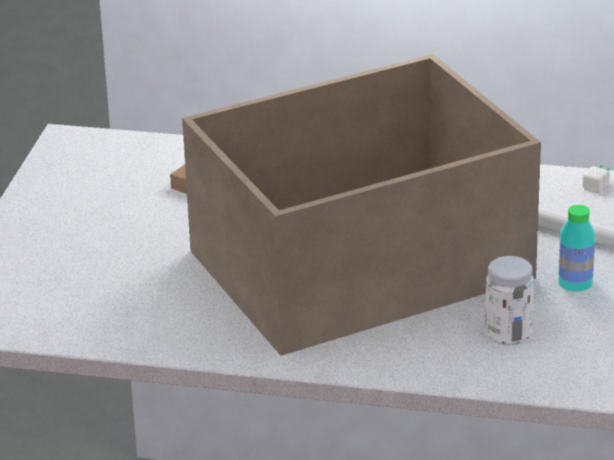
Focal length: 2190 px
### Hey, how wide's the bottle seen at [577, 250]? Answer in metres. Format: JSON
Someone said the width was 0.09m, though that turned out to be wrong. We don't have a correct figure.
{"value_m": 0.05}

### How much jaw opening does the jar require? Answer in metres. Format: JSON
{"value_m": 0.06}

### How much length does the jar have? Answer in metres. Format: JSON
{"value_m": 0.12}

